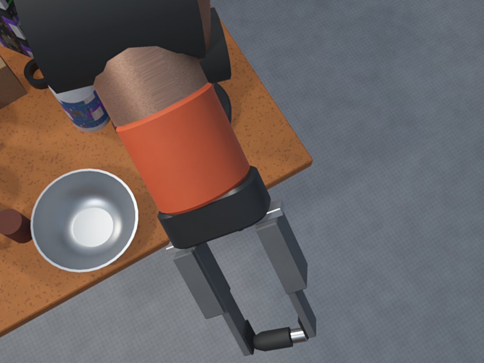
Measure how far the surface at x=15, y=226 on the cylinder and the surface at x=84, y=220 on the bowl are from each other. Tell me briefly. About 99 mm.
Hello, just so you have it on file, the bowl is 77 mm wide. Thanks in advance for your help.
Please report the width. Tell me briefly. I'll go with the given 77 mm.
